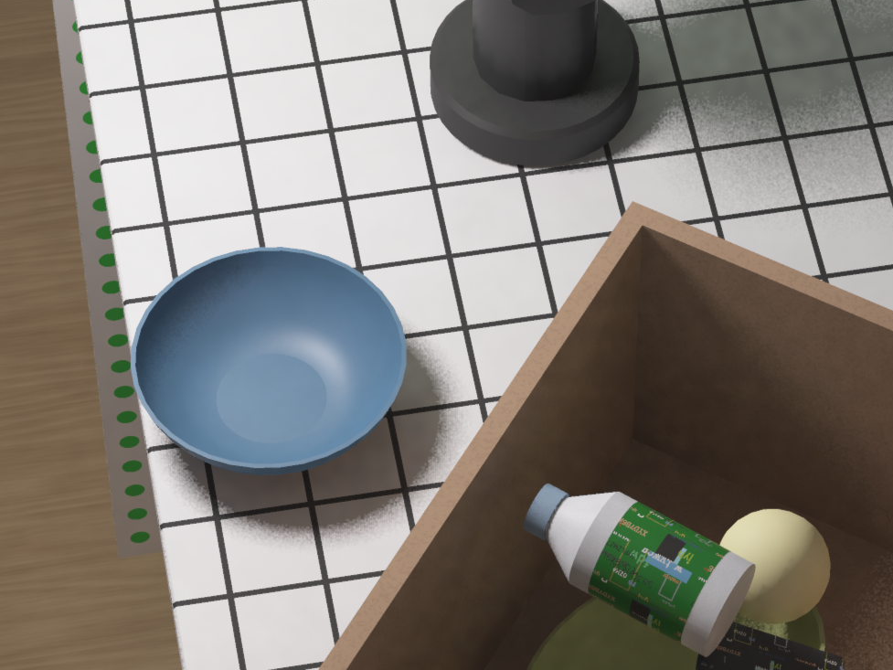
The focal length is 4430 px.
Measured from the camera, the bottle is 249 centimetres away.
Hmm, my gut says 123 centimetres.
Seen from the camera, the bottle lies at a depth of 249 centimetres.
